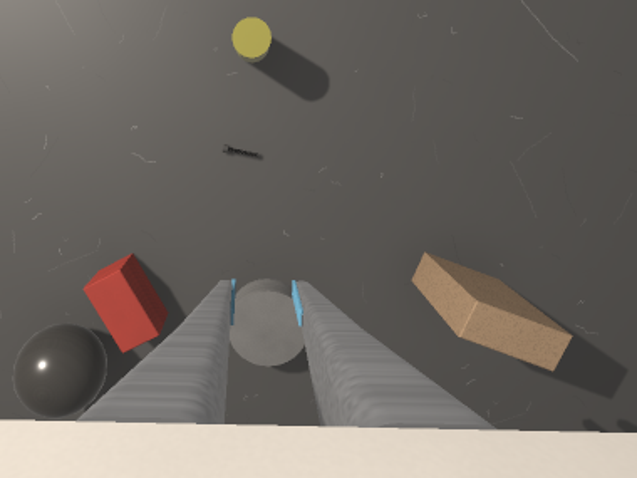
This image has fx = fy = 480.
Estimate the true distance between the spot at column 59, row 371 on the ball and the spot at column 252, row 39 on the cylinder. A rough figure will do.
0.26 m
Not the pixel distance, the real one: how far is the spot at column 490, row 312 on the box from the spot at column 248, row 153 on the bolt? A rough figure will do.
0.19 m
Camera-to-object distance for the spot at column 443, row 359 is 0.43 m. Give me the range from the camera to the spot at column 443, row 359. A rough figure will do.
0.43 m
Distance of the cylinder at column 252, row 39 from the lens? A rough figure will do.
0.29 m
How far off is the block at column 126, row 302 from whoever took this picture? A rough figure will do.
0.34 m
